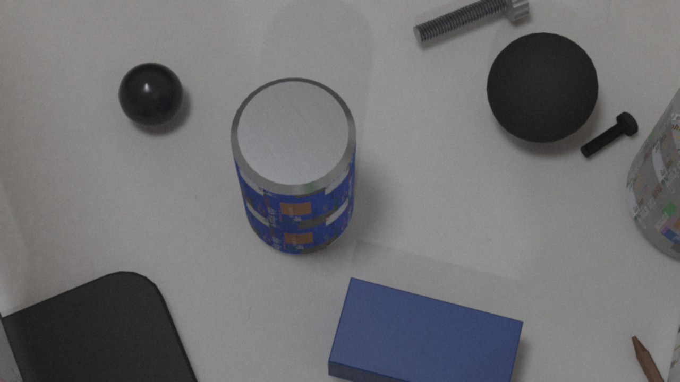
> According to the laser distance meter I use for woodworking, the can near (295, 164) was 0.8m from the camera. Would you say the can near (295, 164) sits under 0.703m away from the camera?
no
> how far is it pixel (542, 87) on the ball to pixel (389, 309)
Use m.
roughly 0.192m
